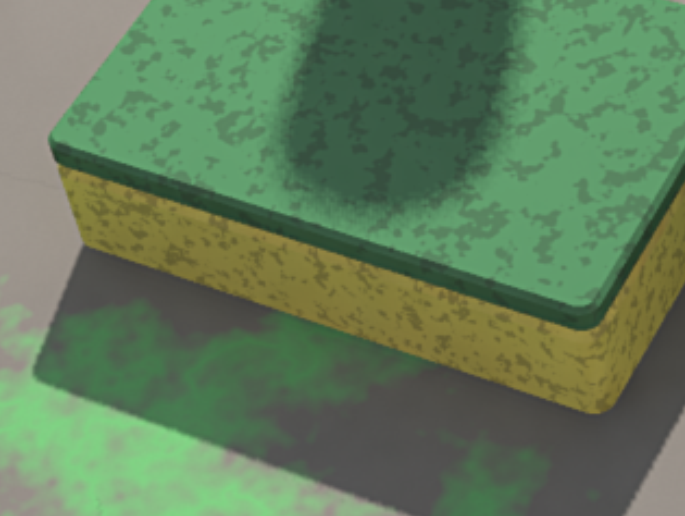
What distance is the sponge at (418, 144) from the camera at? 0.487 metres
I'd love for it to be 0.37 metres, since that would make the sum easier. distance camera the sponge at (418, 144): 0.487 metres
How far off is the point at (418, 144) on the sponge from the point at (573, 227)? 0.033 metres
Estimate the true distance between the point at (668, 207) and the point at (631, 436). 0.038 metres
